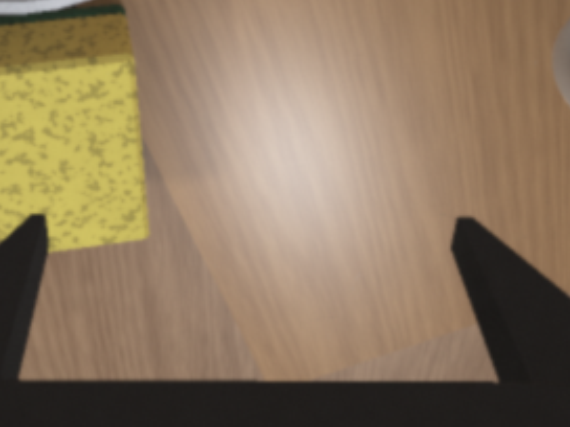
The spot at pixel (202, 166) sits 14 in from the camera.
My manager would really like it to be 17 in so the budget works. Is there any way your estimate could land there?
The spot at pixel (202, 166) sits 14 in from the camera.
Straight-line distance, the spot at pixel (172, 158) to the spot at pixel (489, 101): 5.5 in.
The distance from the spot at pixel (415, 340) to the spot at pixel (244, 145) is 7.5 in.
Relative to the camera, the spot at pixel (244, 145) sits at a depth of 13.8 in.
